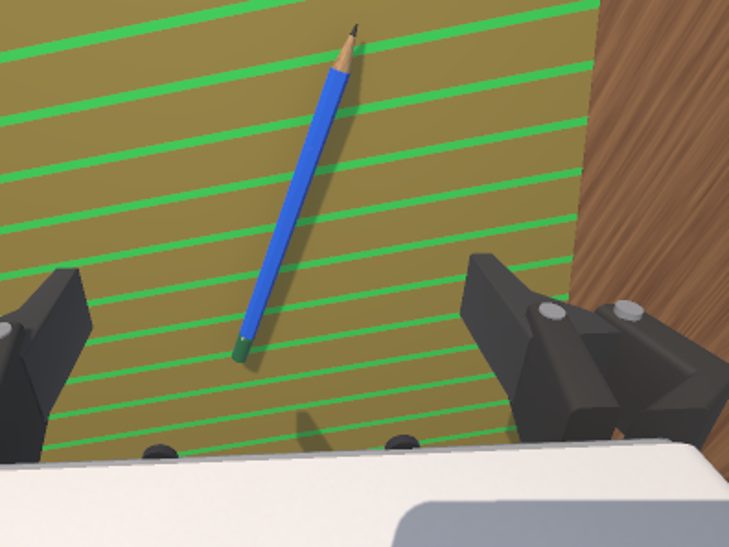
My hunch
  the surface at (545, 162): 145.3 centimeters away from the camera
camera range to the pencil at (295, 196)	17.4 centimeters.
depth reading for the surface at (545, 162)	19.5 centimeters.
